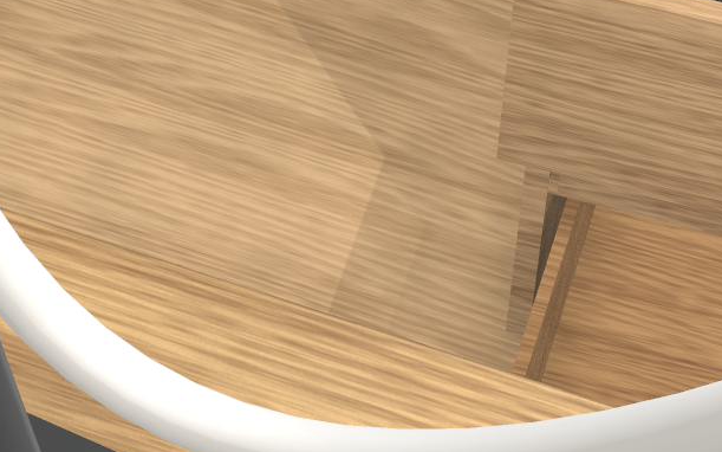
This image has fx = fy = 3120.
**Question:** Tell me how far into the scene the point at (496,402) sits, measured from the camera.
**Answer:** approx. 84cm

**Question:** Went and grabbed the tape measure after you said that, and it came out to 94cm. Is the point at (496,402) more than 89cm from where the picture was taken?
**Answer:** yes

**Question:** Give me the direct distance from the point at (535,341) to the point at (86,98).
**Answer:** approx. 45cm

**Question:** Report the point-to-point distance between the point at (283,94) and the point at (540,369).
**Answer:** approx. 33cm

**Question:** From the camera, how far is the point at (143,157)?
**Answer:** approx. 225cm

